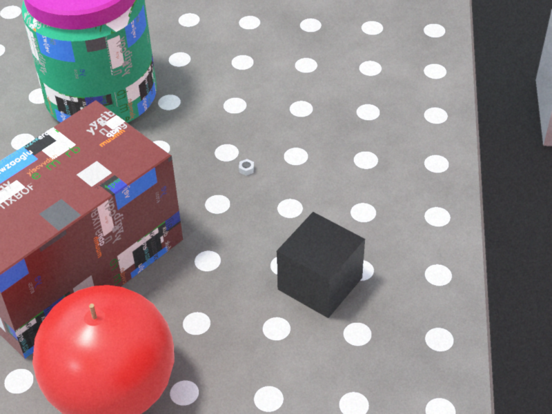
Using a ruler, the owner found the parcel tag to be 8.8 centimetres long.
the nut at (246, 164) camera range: 69 centimetres.
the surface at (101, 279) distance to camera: 61 centimetres.
